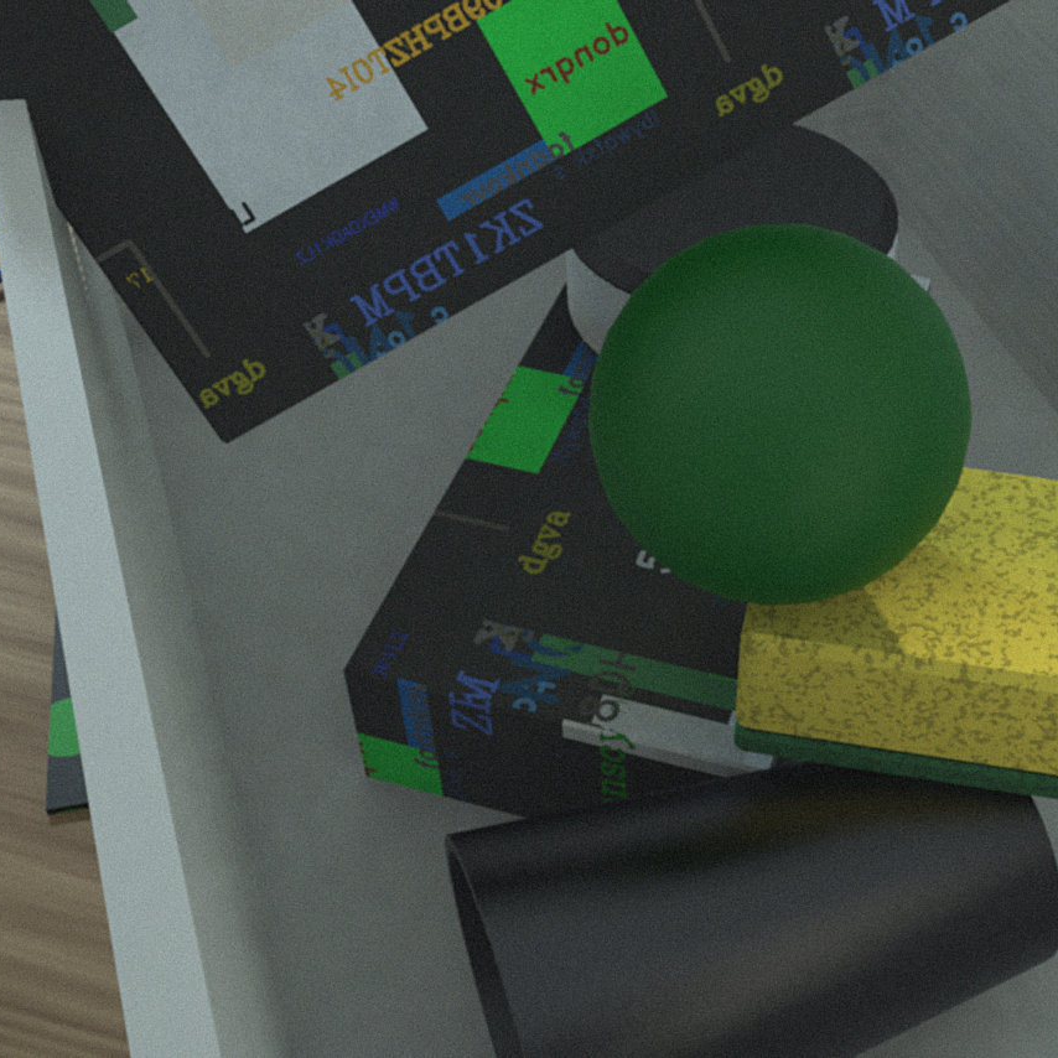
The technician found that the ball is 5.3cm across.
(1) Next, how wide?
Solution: 5.3cm
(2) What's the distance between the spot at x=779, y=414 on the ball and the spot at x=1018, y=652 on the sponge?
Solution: 6cm
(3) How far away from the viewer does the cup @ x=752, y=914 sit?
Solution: 24.3cm
